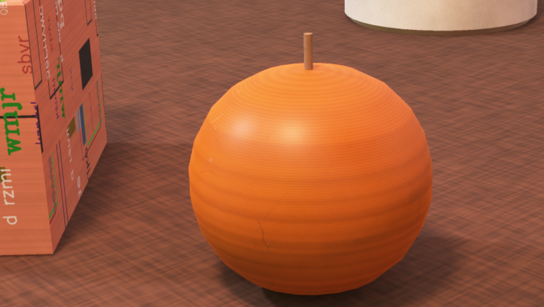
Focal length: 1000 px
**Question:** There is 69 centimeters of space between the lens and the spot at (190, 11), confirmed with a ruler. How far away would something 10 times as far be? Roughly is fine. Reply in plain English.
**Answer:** It works out to 690 centimeters.

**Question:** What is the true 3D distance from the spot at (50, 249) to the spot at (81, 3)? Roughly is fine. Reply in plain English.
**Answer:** 11 centimeters

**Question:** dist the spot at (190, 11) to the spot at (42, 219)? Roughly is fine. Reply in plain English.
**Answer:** Straight line: 39 centimeters.

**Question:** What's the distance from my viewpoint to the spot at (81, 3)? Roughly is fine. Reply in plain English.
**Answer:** 38 centimeters from the camera.

